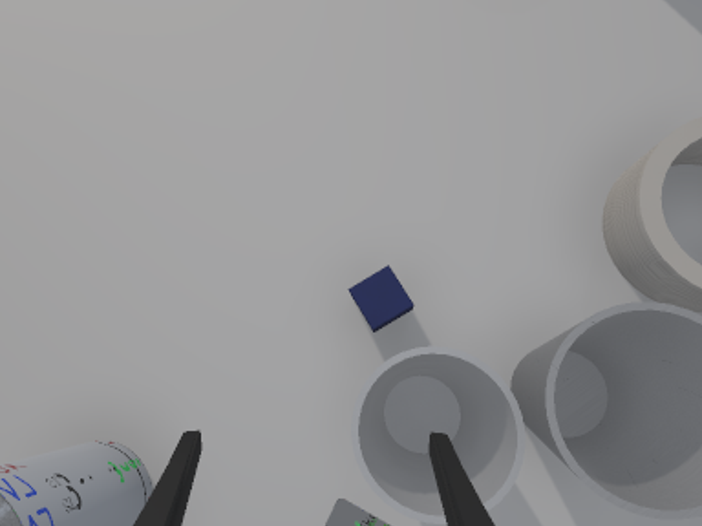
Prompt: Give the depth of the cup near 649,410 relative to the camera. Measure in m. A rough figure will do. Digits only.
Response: 0.27

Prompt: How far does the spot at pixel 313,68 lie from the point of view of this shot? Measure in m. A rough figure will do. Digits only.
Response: 0.36

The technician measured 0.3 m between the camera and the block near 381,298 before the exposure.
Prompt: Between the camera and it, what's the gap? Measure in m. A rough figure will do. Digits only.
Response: 0.3

